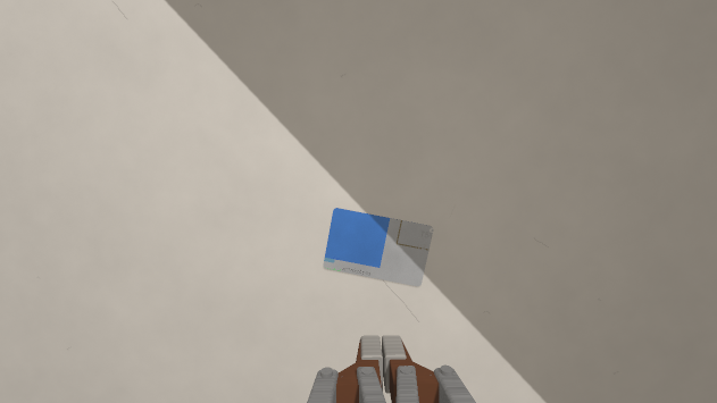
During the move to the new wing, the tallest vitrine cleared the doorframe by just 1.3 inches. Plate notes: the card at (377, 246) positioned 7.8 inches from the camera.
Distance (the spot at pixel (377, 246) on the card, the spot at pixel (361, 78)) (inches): 4.3
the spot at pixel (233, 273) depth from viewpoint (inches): 8
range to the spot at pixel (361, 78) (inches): 7.4
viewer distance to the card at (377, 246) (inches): 7.8
